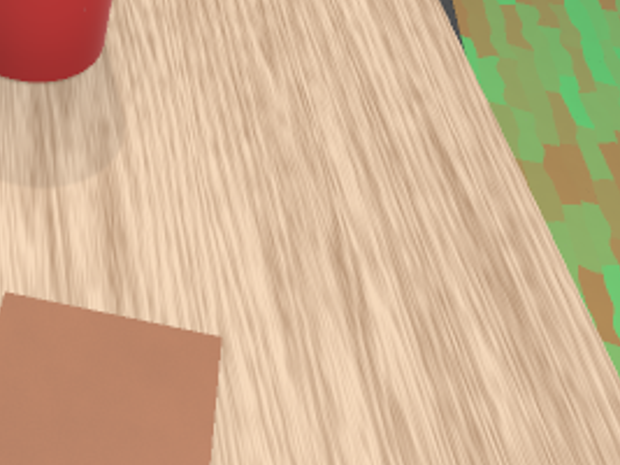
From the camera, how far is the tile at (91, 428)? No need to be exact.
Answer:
25 cm
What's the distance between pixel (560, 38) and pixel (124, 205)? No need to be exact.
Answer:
202 cm
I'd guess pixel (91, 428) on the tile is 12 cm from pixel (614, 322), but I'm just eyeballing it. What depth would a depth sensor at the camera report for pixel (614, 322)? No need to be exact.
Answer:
166 cm
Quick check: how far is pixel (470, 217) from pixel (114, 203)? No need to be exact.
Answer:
14 cm
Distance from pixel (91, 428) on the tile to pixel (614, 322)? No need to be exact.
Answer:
154 cm
